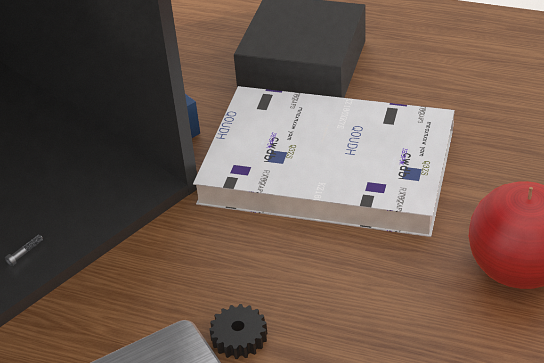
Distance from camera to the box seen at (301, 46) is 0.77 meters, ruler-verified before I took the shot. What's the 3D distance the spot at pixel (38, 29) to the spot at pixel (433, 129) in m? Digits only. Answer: 0.29
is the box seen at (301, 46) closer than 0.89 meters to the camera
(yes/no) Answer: yes
